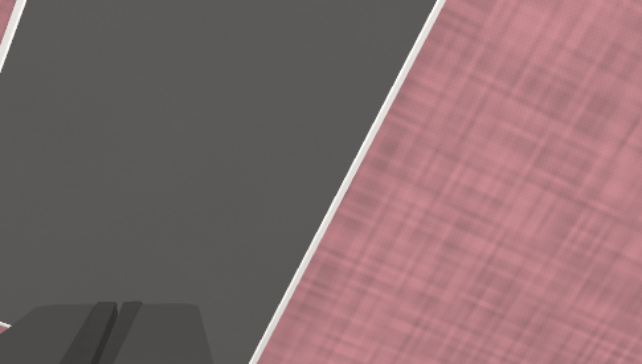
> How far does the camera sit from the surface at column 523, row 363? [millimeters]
207 mm
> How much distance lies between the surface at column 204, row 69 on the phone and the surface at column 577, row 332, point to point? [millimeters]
108 mm
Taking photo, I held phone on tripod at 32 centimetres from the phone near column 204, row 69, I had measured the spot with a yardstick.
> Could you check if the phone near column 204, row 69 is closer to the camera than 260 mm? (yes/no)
no
